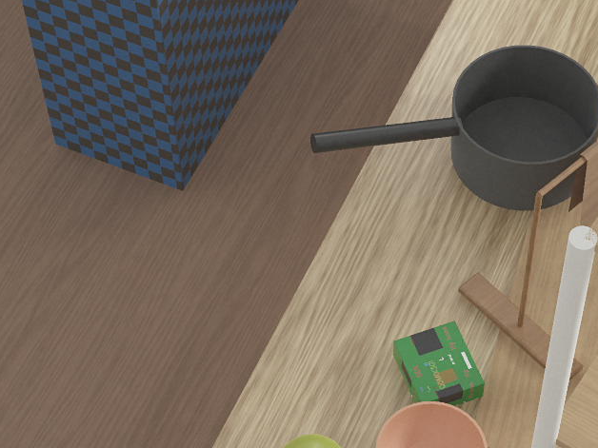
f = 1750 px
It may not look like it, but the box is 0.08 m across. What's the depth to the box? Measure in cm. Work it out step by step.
Physical size ~ 8.0 cm (from the question)
Endpoints: (405, 383), (470, 354)
Size in pixels = sqrt((470 - 405)**2 + (383 - 354)**2) = 71 px
Depth = focal length * physical size / size in pixels = 1750 * 8.0 / 71 = 197.2 cm
